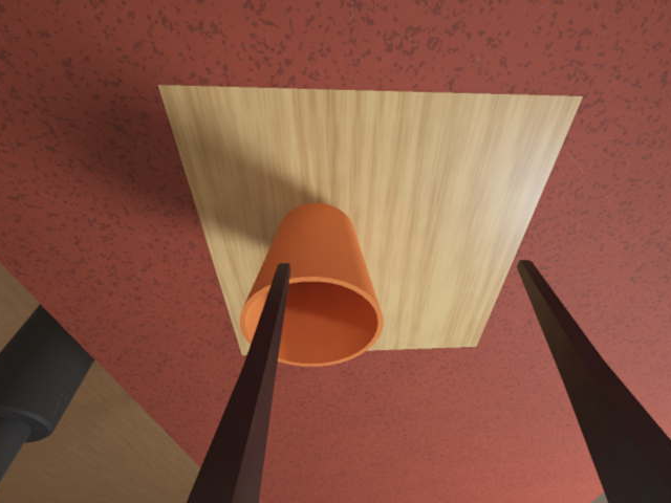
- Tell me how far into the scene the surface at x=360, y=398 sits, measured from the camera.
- 17.2 inches, roughly.
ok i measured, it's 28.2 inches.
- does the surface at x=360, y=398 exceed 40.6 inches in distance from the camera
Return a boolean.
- false
